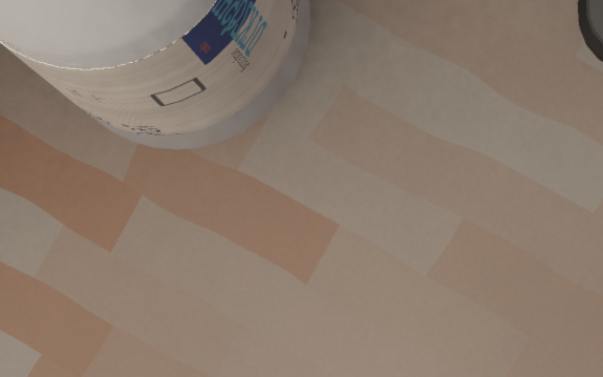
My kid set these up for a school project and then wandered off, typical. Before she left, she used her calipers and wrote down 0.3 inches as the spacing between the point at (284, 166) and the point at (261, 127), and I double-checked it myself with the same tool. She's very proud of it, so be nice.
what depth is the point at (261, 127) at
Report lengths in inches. 16.7
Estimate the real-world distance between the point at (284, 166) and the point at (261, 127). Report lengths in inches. 0.3
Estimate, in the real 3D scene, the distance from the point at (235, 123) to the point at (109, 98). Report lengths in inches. 1.6
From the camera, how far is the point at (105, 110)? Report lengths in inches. 15.5
